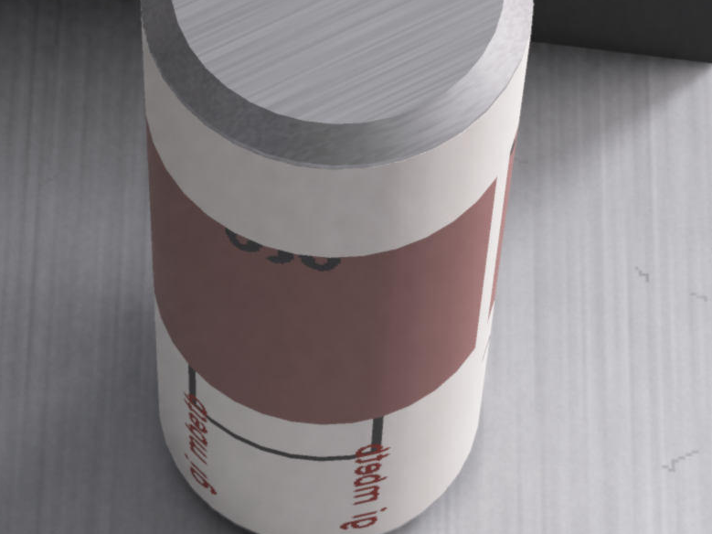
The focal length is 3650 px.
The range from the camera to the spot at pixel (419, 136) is 48 cm.
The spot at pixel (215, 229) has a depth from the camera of 51 cm.
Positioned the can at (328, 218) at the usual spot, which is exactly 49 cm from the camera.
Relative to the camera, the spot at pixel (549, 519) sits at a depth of 60 cm.
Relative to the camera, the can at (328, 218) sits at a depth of 49 cm.
